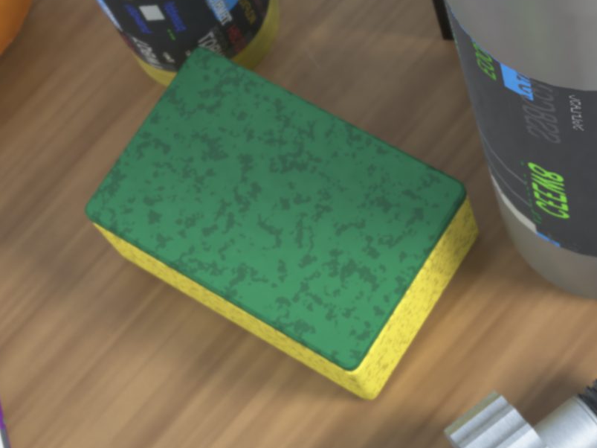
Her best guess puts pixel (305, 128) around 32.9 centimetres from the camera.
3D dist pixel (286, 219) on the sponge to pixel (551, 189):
9.2 centimetres
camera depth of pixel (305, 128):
49.9 centimetres
